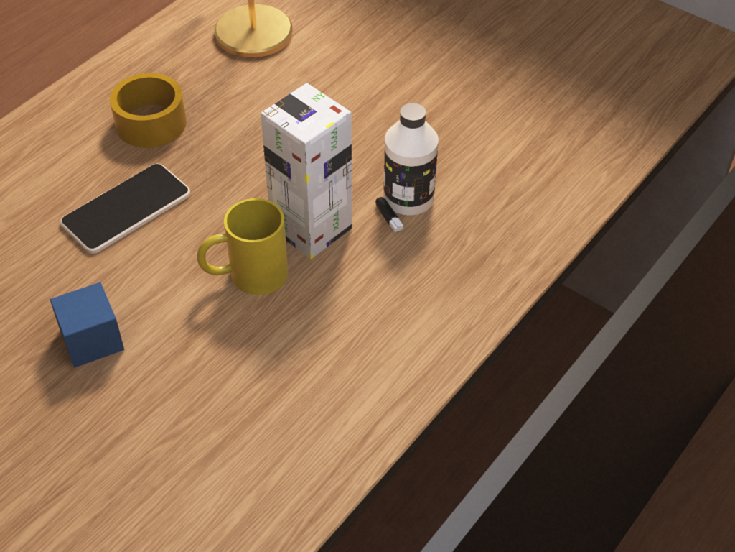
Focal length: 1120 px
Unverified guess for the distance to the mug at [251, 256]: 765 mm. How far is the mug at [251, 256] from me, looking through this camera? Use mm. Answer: 1257 mm.
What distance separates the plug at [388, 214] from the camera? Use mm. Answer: 1375 mm.
